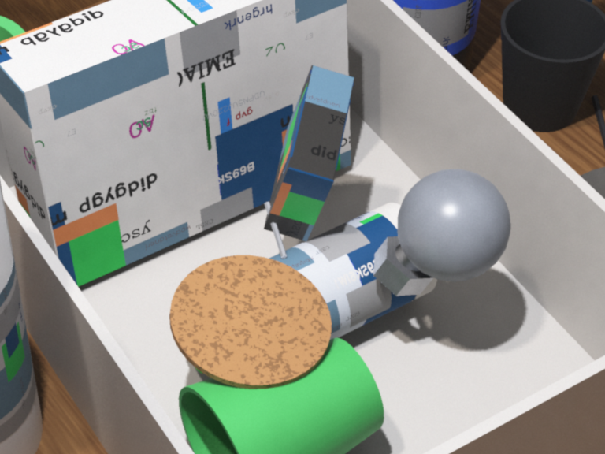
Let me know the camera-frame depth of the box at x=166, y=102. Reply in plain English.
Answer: Its depth is about 90.9cm.
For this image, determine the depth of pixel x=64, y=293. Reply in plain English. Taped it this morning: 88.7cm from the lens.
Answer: 88.7cm from the camera.
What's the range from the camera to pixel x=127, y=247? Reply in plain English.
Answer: 104.4cm from the camera.
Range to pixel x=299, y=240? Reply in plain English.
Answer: That's 108.5cm.
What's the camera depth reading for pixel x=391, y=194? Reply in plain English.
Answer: 112cm.
